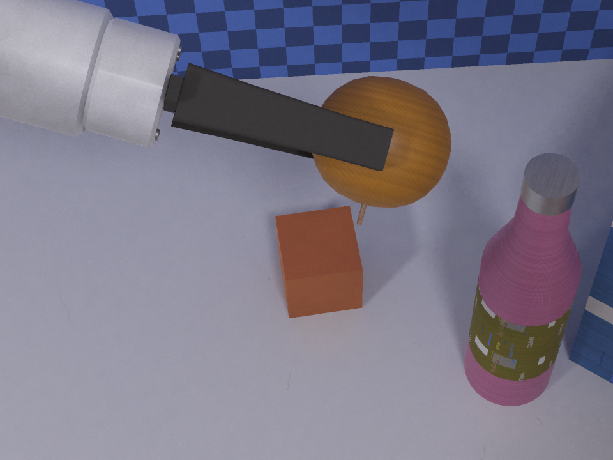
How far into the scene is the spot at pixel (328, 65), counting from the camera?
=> approx. 1006 mm
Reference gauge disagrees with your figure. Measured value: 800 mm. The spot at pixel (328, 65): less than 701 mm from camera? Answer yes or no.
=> no
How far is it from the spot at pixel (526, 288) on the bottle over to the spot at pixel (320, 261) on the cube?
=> approx. 140 mm
